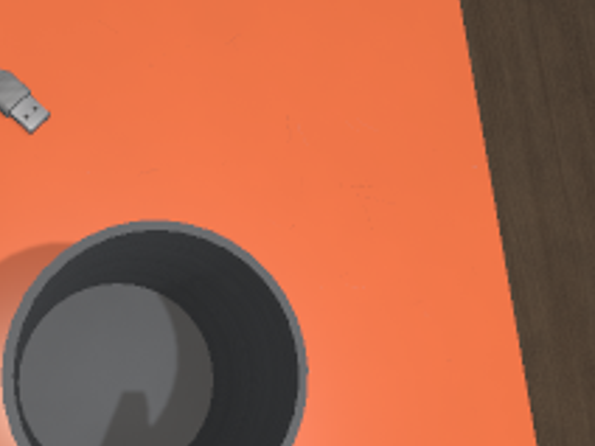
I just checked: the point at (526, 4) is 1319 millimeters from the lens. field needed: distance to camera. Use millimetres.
1319
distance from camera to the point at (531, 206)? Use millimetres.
1208
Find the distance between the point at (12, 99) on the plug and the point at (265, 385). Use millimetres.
162
